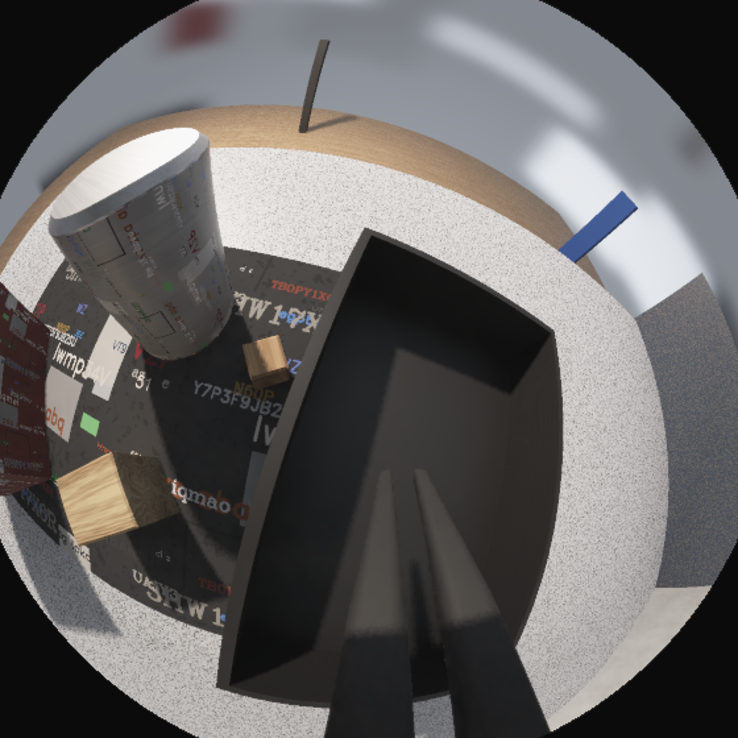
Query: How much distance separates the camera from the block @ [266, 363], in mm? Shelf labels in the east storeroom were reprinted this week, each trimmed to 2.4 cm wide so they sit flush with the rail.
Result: 120
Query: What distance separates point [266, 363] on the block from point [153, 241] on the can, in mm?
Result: 79
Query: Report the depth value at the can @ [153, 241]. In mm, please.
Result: 55
